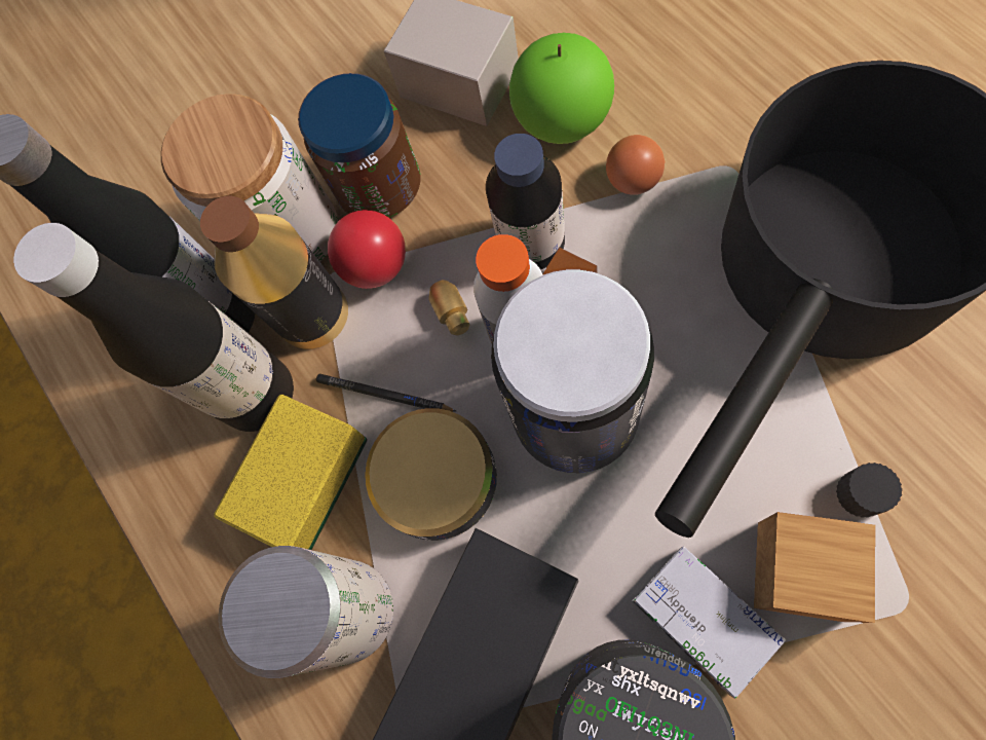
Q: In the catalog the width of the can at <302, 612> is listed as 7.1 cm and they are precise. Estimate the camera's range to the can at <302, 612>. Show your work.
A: Real span ≈ 7.1 cm, as given
Opposite edges: (292, 546), (317, 670)
Span in pixels = √((317 − 292)² + (670 − 546)²) = 126 px
Focal length ≈ 760 px
Distance from the camera = focal length × real span / span in pixels = 760 × 7.1 / 126 = 42.8 cm
